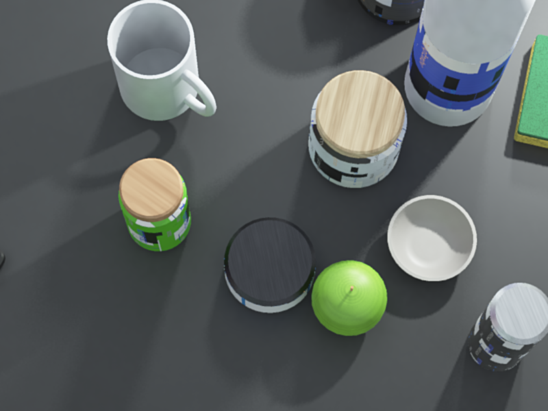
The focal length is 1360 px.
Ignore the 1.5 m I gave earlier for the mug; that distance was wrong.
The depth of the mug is 1.3 m.
